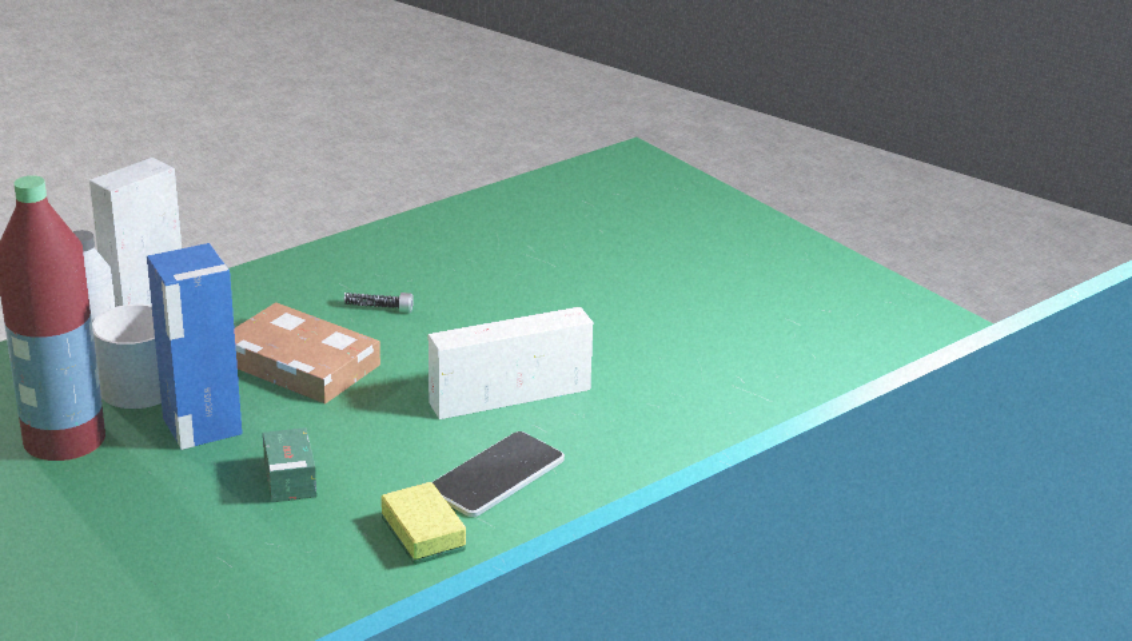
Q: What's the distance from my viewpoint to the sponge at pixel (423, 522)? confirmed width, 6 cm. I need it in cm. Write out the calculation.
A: Physical size = 6.0 cm (from the question)
Edge pixels: (397, 540), (448, 505)
Size in the image = √((448 − 397)² + (540 − 505)²) = 62 px
Focal length ≈ 1790 px
Distance from the camera = focal length × physical size ÷ size in the image = 1790 × 6.0 ÷ 62 = 173.2 cm
